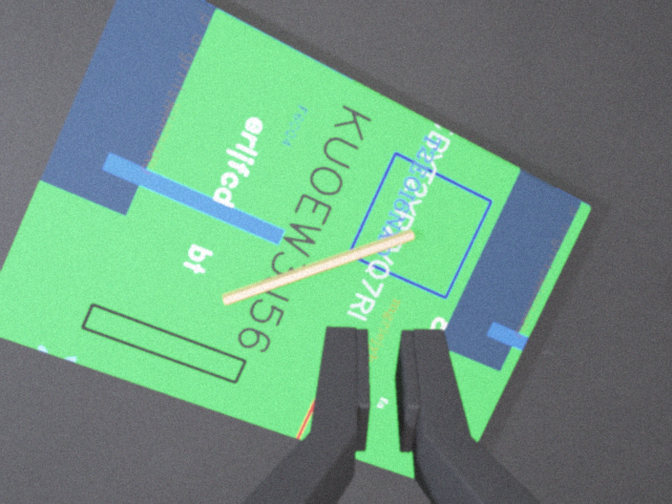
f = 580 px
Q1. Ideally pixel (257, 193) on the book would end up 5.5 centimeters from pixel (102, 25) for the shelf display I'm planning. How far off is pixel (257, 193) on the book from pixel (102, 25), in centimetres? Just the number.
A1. 7.9

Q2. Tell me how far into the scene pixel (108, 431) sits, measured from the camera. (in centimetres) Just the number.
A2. 22.6

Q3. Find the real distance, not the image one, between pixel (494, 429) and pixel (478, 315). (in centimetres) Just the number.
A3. 6.1

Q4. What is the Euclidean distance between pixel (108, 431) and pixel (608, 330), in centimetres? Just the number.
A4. 22.1

